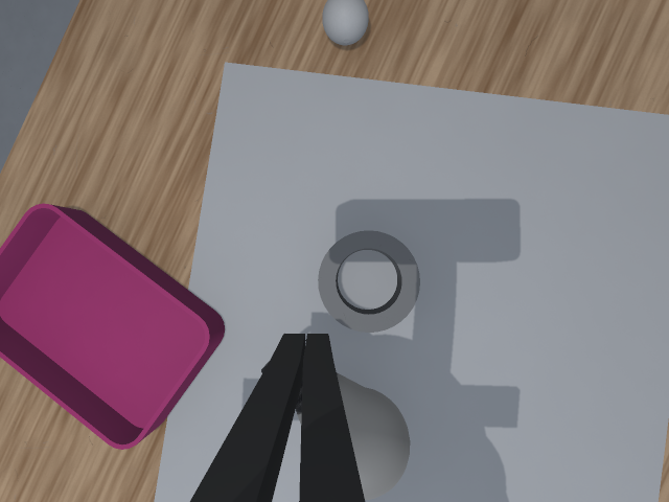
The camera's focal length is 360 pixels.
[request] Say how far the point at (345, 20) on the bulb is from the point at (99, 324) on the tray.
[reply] 205 mm.
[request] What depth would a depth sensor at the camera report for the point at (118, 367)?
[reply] 197 mm.
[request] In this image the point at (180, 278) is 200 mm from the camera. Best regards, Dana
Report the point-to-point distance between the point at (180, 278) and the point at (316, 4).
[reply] 170 mm.
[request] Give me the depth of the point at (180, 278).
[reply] 200 mm.
